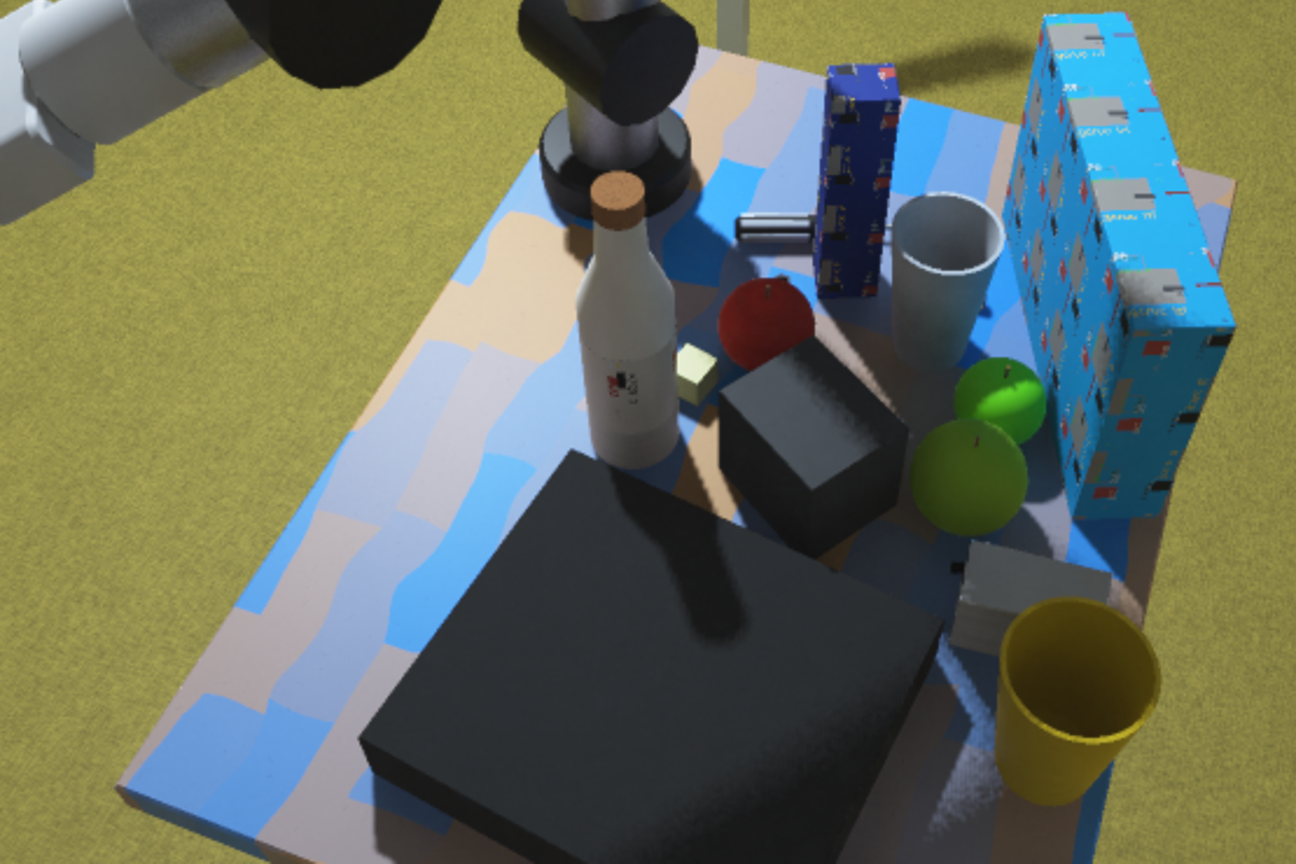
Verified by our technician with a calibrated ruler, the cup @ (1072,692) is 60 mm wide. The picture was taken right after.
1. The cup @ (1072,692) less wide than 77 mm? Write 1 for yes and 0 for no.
1
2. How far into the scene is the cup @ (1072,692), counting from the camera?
Approx. 629 mm.
